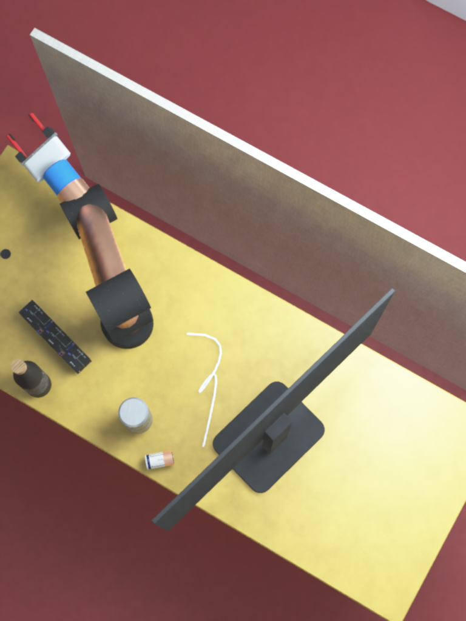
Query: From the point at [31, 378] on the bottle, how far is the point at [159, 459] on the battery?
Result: ~0.34 m.
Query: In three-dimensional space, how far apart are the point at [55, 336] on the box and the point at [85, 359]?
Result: ~0.09 m.
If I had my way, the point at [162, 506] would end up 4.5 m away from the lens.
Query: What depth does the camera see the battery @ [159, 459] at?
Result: ~2.34 m.
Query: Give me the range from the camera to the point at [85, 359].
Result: ~2.39 m.
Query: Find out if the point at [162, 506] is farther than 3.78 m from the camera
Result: No.
